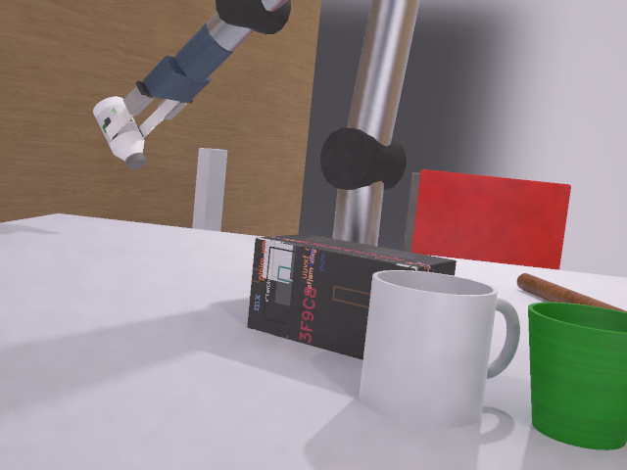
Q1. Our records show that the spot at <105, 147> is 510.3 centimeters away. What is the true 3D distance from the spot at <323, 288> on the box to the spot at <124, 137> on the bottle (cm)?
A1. 76.5

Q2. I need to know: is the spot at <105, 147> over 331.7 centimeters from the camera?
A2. Yes

